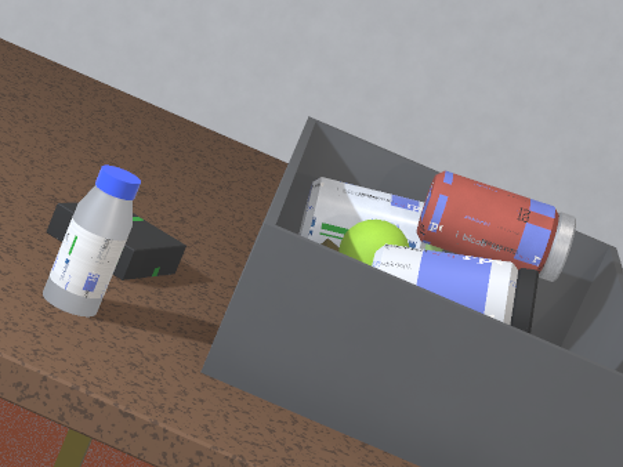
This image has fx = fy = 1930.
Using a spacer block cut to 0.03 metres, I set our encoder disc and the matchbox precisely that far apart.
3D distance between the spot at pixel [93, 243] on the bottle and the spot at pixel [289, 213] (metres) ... 0.41
